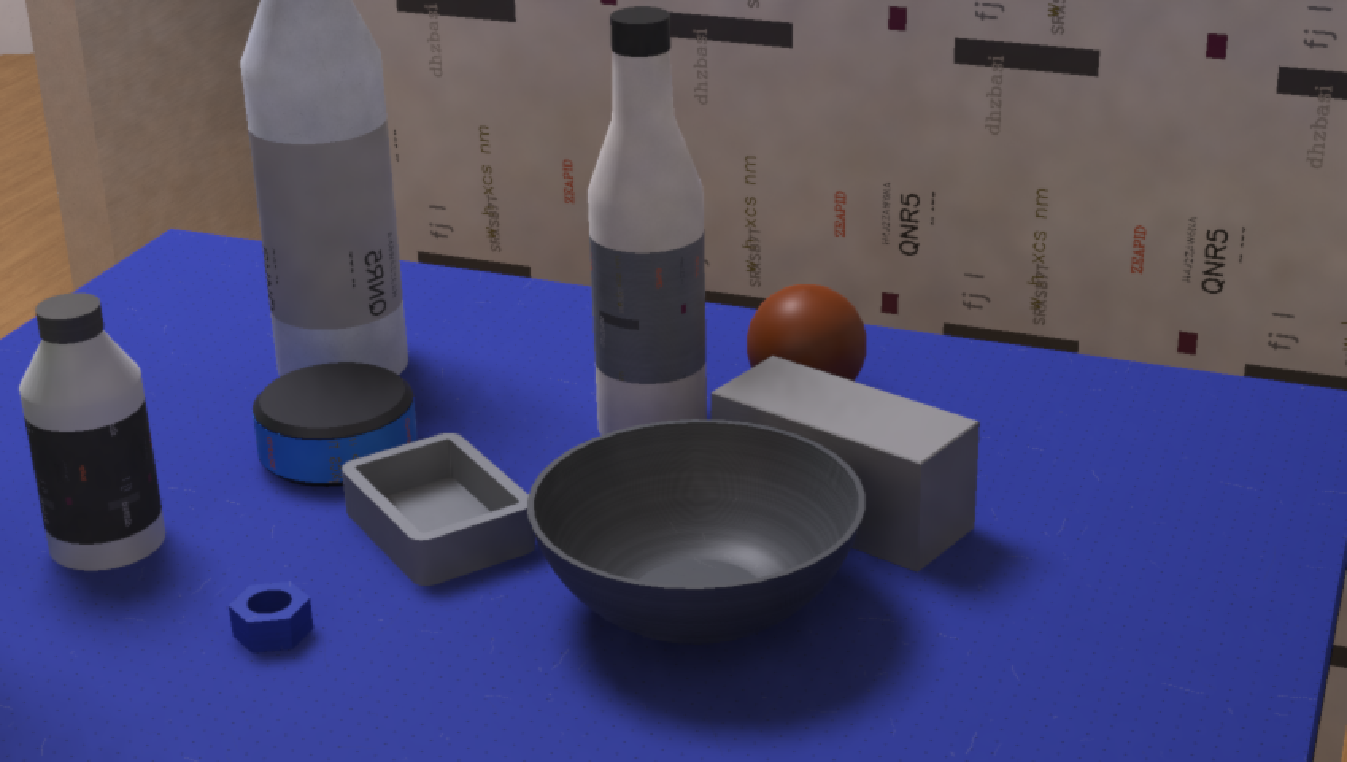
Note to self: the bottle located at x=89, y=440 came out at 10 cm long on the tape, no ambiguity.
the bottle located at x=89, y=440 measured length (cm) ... 10
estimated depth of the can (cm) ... 78
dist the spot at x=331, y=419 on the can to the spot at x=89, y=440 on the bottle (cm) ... 10
